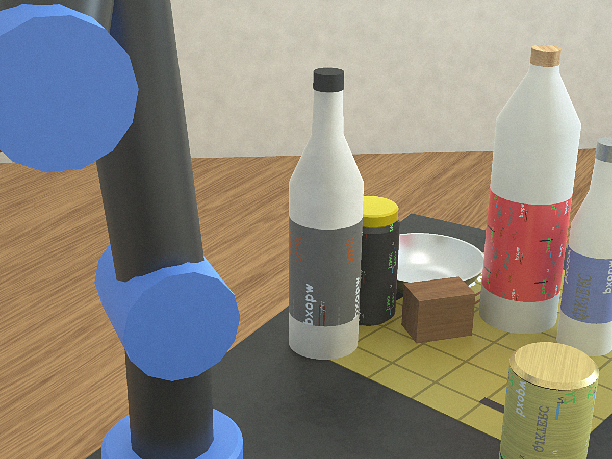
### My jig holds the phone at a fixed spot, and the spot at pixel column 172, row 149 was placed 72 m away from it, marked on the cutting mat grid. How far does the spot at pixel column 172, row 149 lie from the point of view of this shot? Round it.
That 72 m doesn't fit this picture. I'd estimate 72 cm.

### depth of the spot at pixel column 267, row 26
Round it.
375 cm.

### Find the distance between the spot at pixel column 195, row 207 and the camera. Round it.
76 cm.

